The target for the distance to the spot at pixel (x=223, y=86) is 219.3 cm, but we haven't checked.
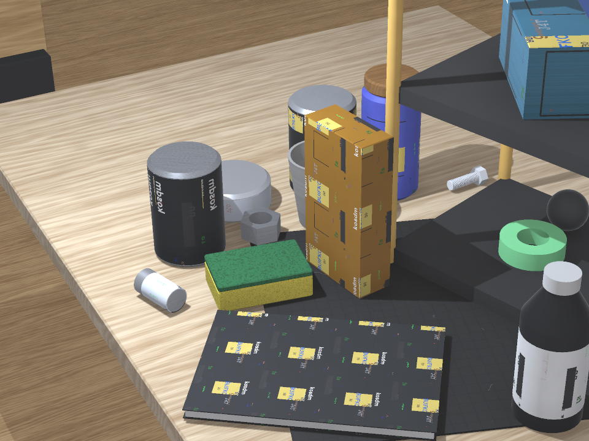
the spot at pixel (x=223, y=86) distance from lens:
162.8 cm
